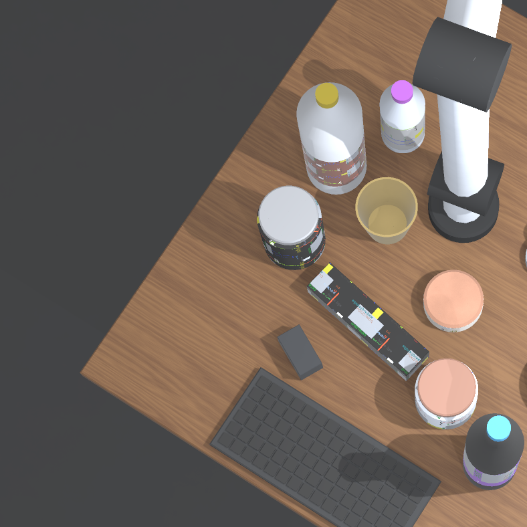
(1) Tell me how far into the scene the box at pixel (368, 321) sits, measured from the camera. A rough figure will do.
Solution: Looks like 2.6 metres.
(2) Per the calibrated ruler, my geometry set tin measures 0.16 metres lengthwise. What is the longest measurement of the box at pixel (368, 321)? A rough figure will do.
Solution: 0.2 metres or so.
